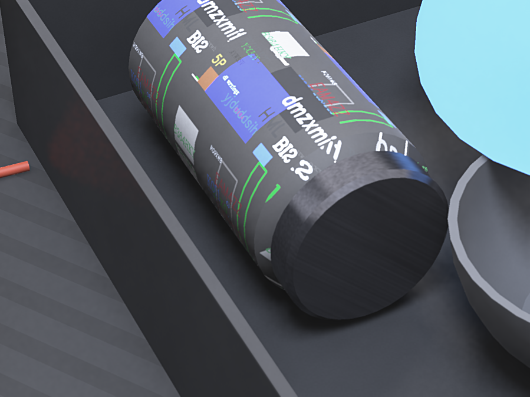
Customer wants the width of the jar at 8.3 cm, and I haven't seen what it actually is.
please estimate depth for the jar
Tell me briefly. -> The distance from the camera to the jar is 54.4 cm.
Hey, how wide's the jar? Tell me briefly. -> The true width of the jar is 6.7 cm.
